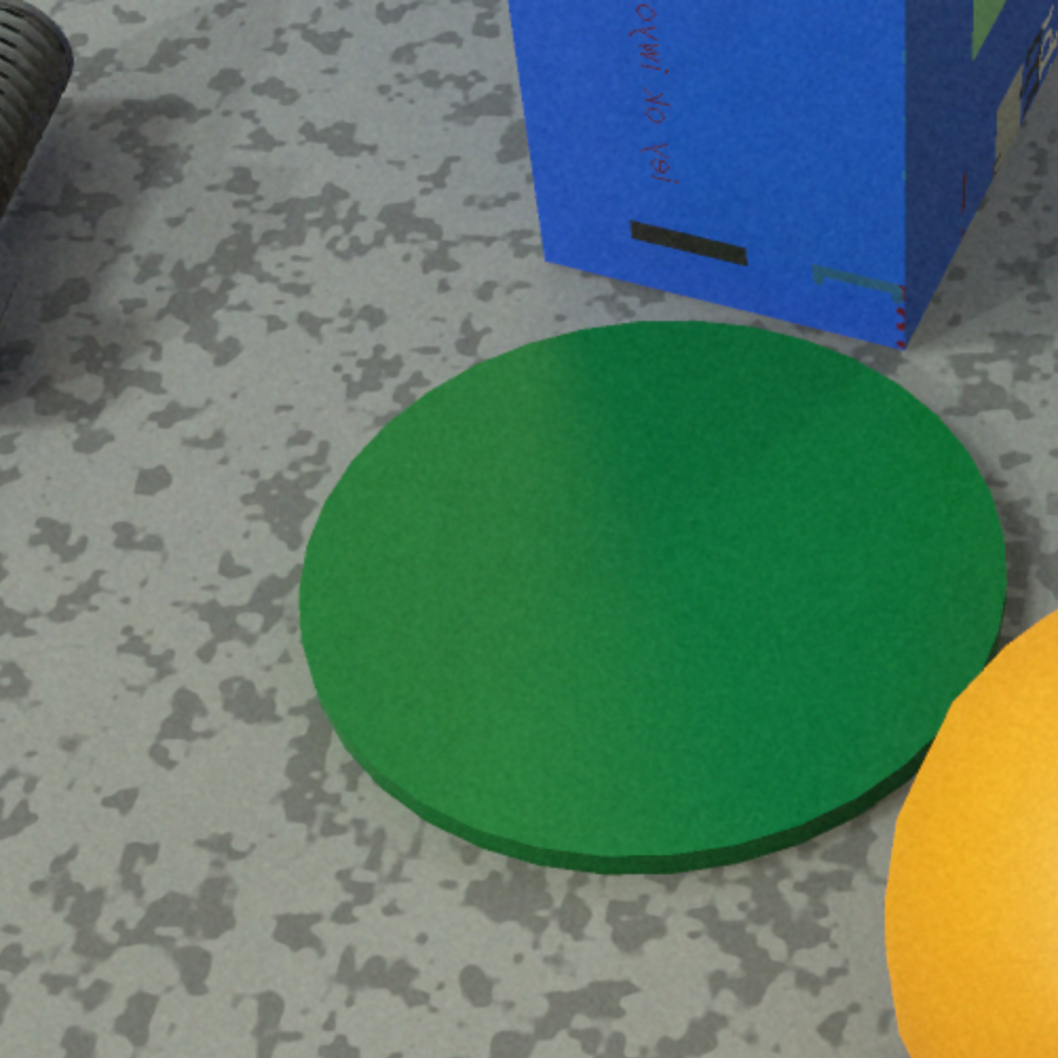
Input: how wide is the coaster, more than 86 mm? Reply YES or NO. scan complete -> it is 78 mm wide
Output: NO.
